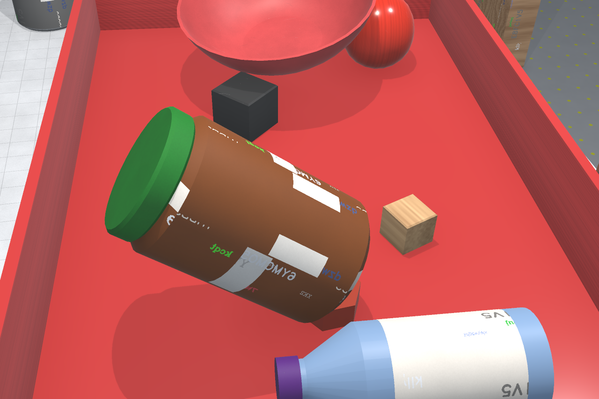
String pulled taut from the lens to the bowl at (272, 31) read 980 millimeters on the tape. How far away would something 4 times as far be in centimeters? That would be 392 centimeters.
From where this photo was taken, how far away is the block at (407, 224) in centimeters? It's 71.7 centimeters away.
